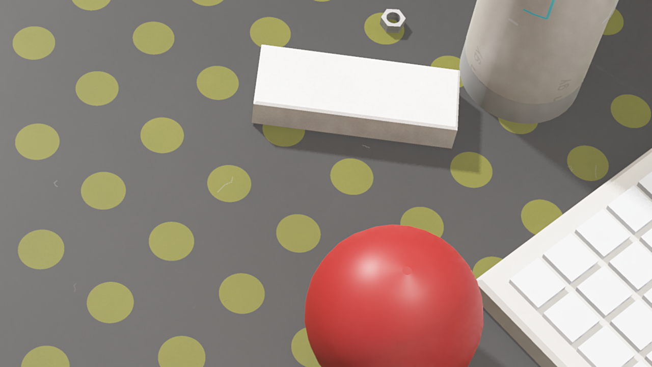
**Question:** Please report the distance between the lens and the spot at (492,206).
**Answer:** 626 mm.

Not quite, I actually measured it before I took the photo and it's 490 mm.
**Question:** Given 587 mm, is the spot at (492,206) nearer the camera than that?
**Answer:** Yep.

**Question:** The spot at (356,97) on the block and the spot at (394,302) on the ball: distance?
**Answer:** 104 mm.

